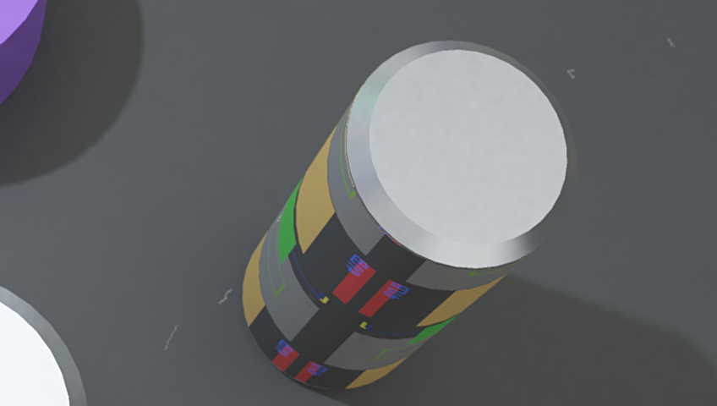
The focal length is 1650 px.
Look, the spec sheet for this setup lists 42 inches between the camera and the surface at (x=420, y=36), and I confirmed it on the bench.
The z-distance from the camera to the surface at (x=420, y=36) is 42 inches.
